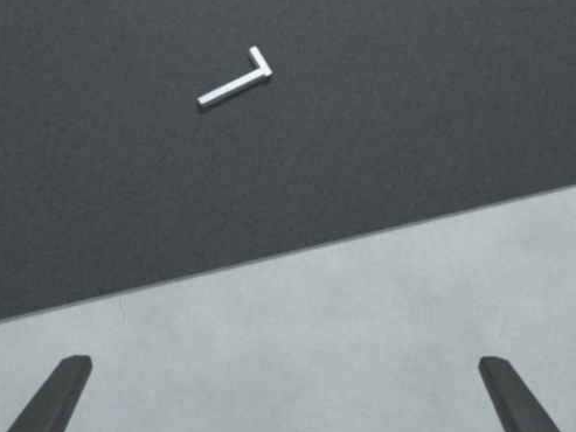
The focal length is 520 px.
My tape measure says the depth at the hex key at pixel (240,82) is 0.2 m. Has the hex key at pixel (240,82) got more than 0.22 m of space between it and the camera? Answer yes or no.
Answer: No.
